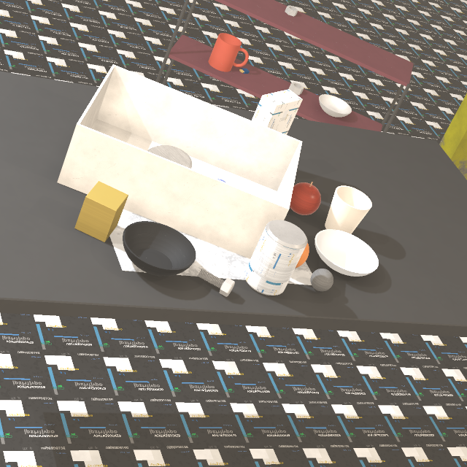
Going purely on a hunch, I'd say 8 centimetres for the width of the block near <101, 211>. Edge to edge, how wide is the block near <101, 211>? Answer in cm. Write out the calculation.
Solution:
Distance ≈ 177.5 cm
Opposite edges: (83, 203), (118, 219)
Span in pixels = √((118 - 83)² + (219 - 203)²) = 38 px
Focal length ≈ 1110 px
Physical span = distance × span in pixels / focal length = 177.5 × 38 / 1110 = 6.1 cm
